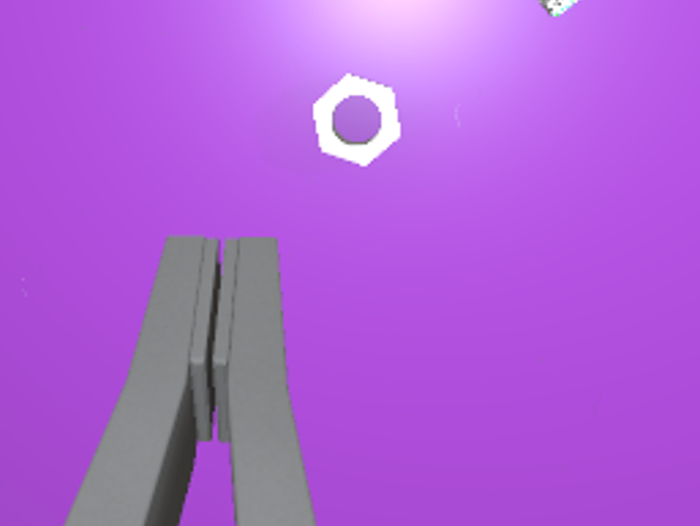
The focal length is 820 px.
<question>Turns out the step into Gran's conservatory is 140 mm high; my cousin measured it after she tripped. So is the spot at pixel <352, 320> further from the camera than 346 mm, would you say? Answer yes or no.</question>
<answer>yes</answer>
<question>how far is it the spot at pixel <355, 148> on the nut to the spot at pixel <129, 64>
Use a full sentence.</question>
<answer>The 3D distance between the spot at pixel <355, 148> on the nut and the spot at pixel <129, 64> comes to 127 mm.</answer>
